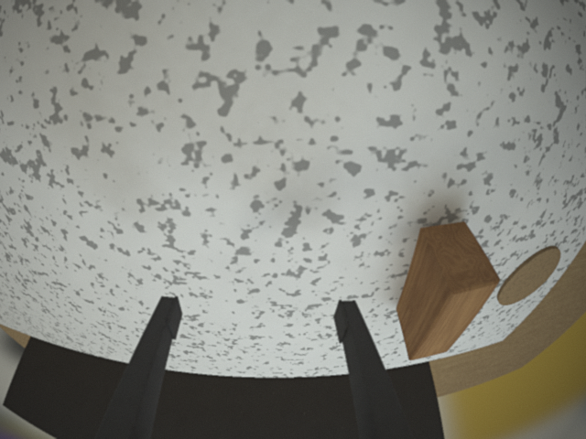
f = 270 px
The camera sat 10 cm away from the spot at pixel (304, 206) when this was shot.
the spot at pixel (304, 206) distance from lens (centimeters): 10
